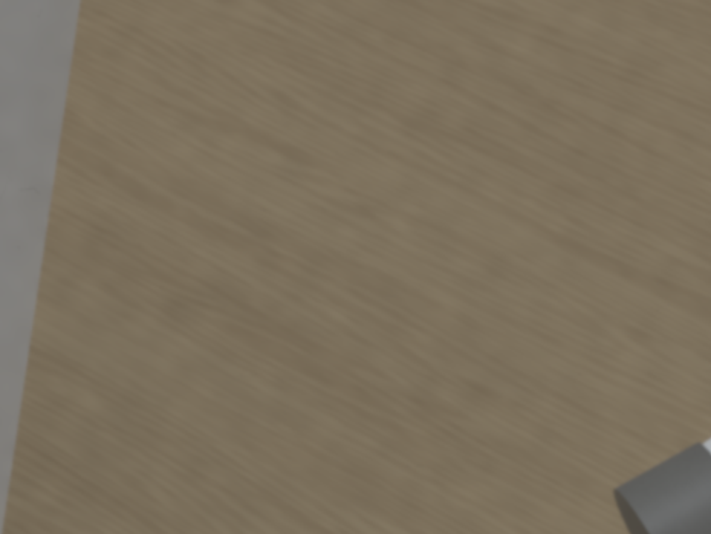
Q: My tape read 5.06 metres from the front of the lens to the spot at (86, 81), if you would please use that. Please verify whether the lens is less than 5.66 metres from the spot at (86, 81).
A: Yes.
